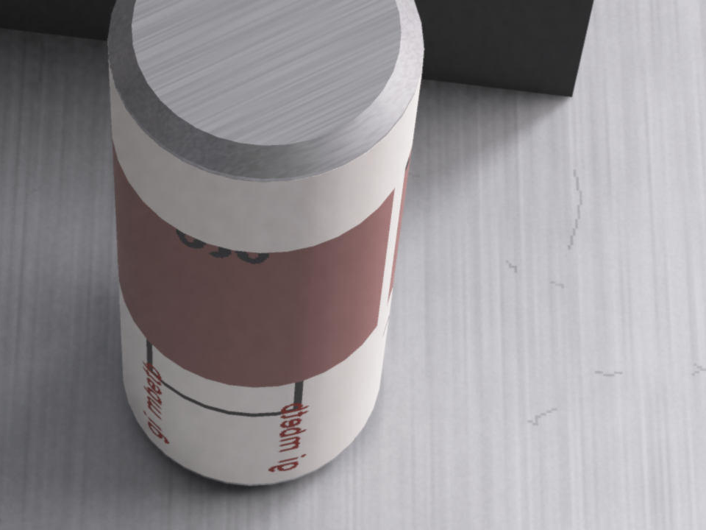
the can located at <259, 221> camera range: 49.3 cm.
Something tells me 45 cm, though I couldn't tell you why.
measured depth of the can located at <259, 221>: 49.3 cm.
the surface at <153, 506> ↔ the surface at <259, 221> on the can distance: 11.7 cm.
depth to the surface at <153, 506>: 59.3 cm.
